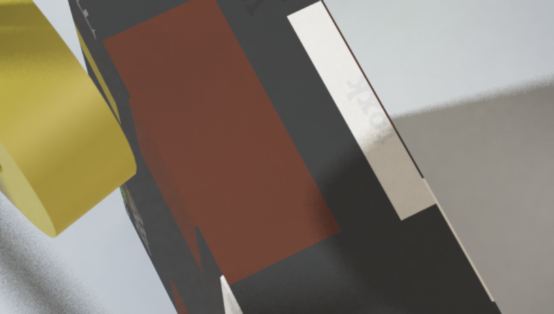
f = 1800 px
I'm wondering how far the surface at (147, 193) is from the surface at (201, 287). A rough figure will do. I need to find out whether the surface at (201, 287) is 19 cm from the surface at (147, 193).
5 cm

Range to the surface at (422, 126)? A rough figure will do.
70 cm

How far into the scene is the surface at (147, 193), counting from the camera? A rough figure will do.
56 cm

